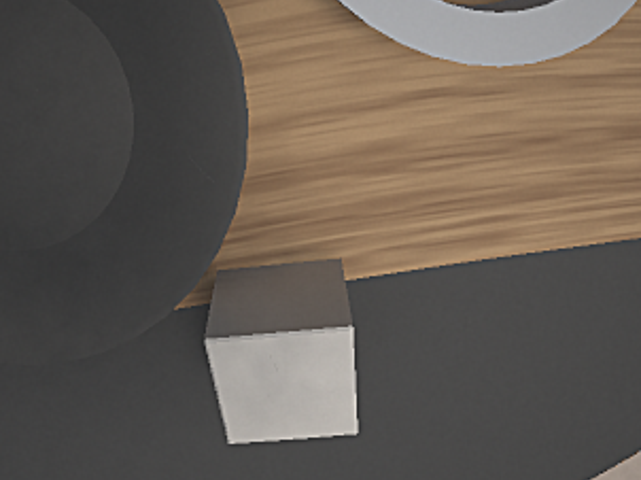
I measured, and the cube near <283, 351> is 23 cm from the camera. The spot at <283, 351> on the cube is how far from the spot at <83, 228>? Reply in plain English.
It comes to 10.9 cm.
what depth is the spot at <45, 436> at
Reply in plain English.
That's 32.1 cm.
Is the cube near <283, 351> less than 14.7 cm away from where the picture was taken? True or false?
False
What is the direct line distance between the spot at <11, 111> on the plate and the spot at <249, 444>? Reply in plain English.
22.1 cm
